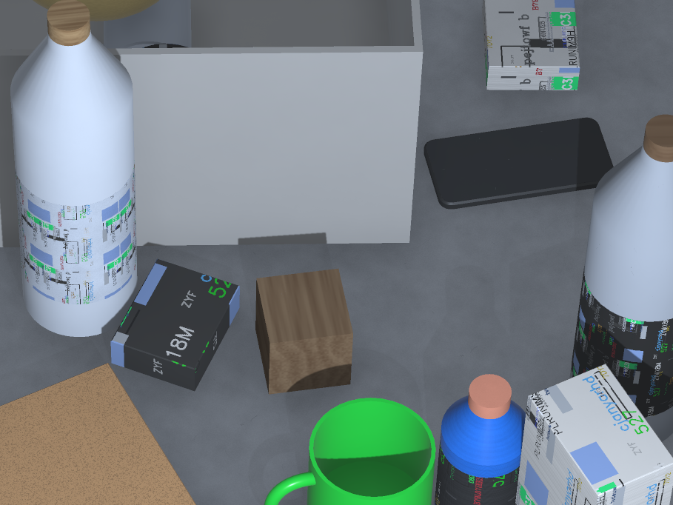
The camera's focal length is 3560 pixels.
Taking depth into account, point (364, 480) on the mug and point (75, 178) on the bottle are 31 cm apart.
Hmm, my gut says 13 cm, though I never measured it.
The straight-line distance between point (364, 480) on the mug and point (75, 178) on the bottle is 31 cm.
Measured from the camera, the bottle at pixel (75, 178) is 257 cm away.
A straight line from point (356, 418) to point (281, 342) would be 9 cm long.
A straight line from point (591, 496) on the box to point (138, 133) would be 48 cm long.
